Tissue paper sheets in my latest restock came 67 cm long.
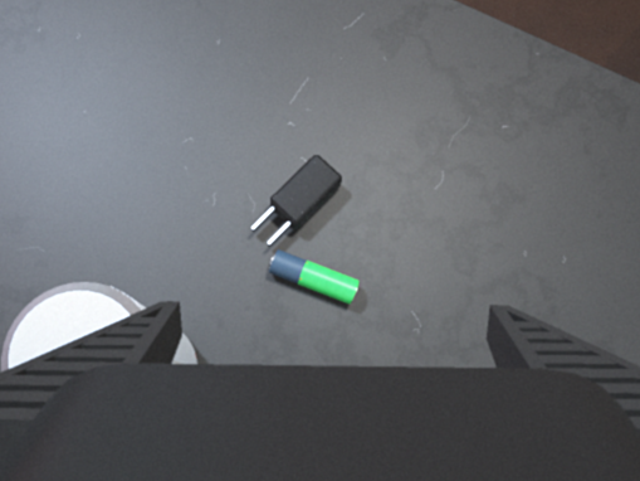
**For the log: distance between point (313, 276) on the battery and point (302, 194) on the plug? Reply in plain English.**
Straight-line distance, point (313, 276) on the battery to point (302, 194) on the plug: 4.8 cm.

